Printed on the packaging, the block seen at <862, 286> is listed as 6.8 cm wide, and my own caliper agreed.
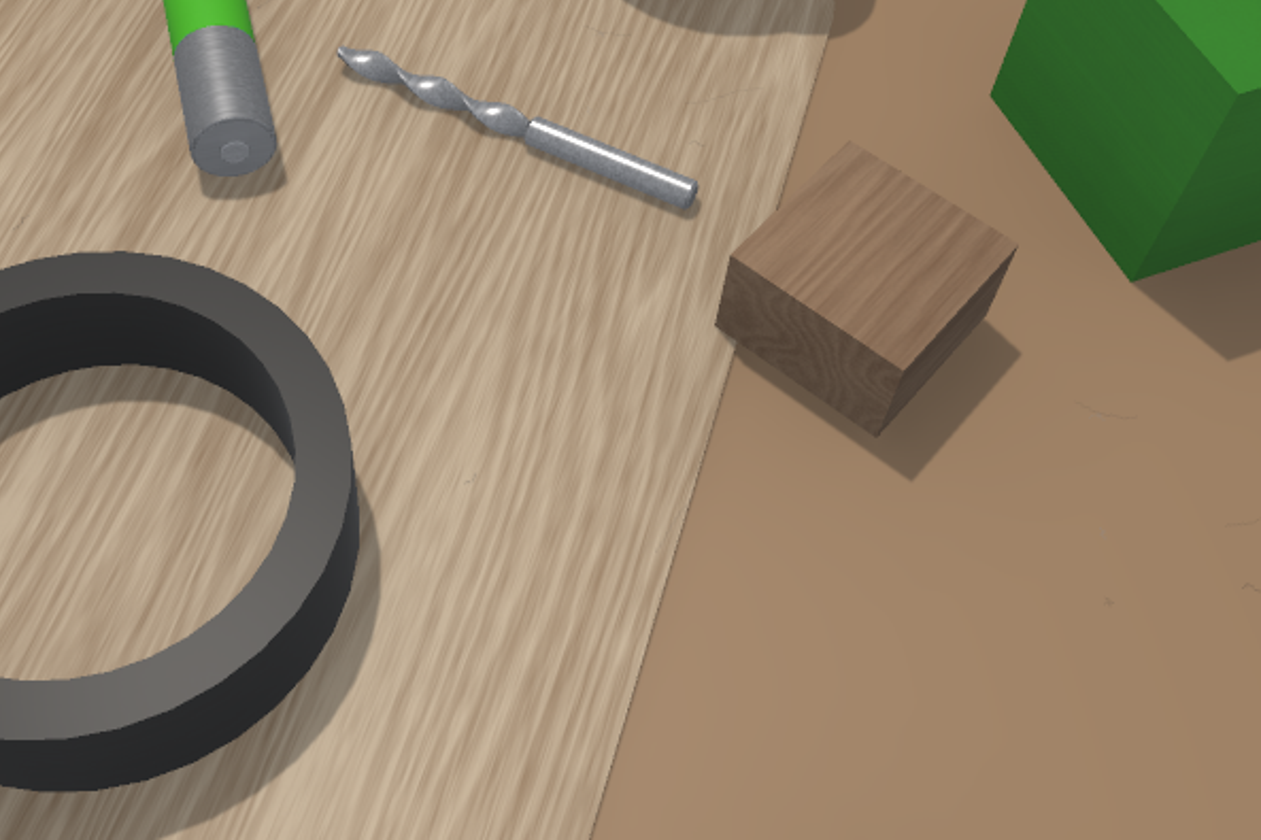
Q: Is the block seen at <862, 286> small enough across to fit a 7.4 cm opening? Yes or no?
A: Yes
